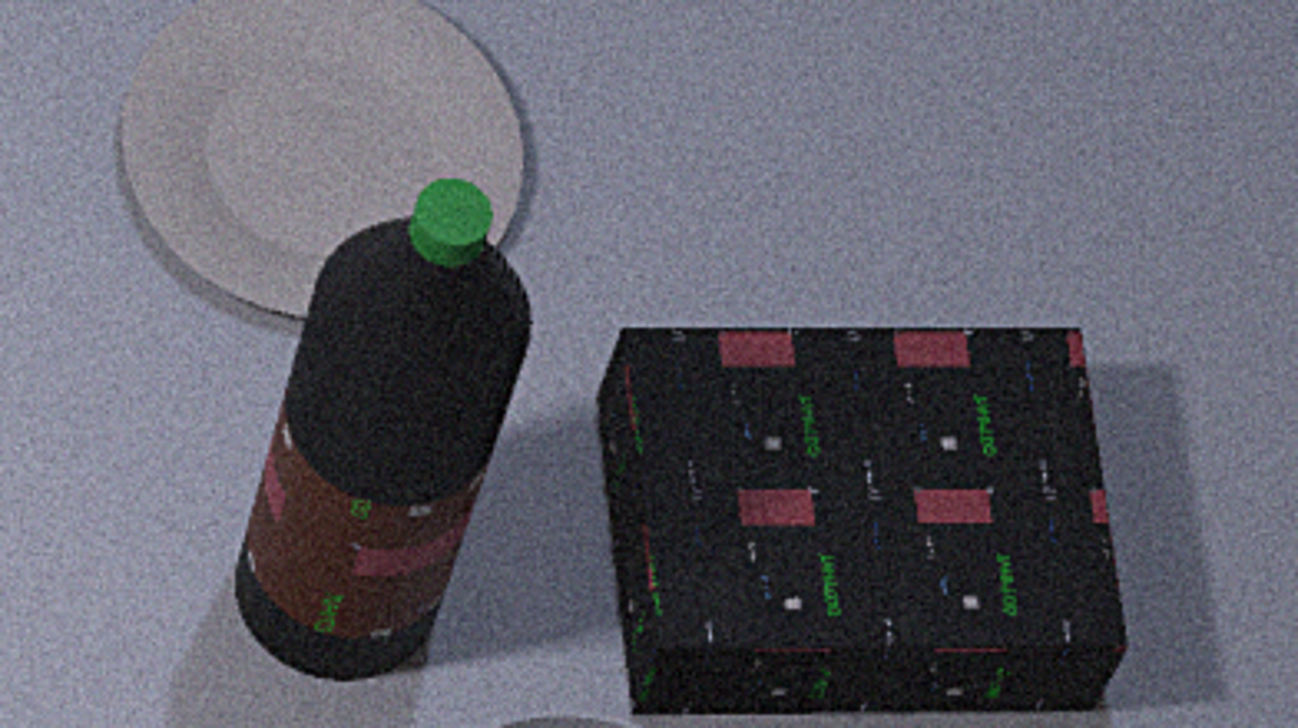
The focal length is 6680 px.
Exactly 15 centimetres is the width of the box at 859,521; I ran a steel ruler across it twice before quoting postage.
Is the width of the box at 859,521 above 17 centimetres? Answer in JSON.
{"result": false}
